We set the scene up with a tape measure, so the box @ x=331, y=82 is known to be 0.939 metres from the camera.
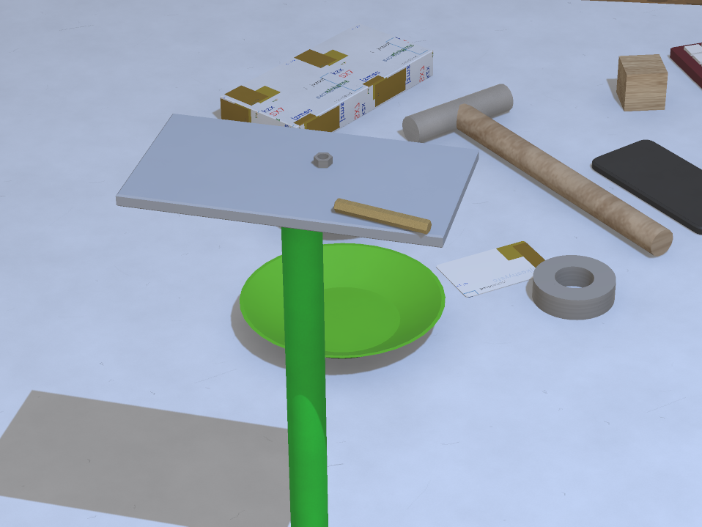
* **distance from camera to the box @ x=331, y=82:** 0.939 metres
